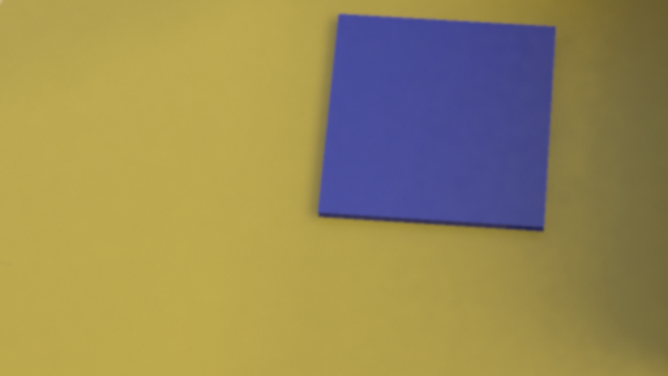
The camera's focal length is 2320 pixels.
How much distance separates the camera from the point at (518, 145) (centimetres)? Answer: 57.6 cm
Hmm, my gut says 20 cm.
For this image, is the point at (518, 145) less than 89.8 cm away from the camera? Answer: yes
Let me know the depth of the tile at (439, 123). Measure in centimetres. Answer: 58 cm
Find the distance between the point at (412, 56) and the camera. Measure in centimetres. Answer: 58.8 cm
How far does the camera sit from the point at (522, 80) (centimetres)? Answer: 58.3 cm
